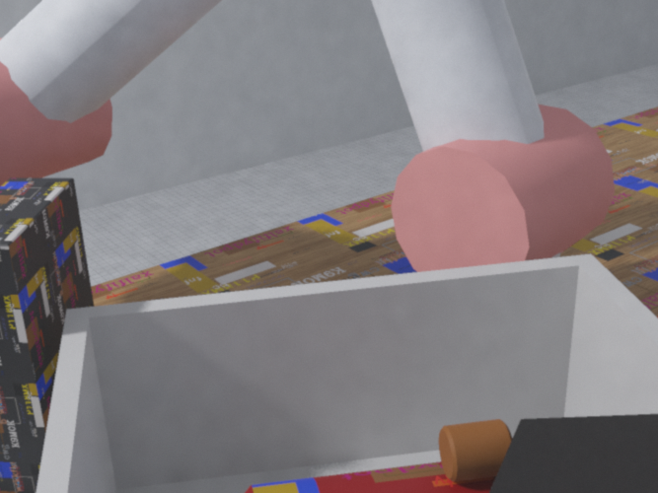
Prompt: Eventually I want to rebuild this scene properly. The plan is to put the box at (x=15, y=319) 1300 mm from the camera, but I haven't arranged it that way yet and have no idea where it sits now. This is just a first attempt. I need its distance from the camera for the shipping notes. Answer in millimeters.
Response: 464 mm.

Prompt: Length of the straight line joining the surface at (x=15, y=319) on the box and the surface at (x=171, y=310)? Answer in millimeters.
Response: 82 mm.

